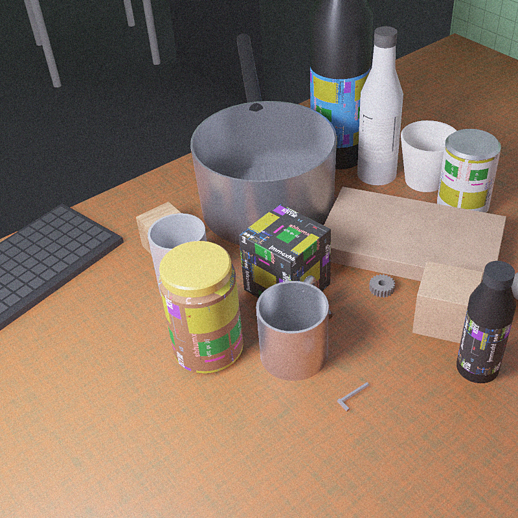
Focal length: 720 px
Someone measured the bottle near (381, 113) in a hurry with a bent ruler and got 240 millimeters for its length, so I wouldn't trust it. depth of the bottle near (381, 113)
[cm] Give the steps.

True size ≈ 23.5 cm
Edges: (375, 185), (386, 26)
Size in the image = √((386 - 375)² + (185 - 26)²) = 159 px
Depth = focal length · true size / size in the image = 720 · 23.5 / 159 = 106.4 cm
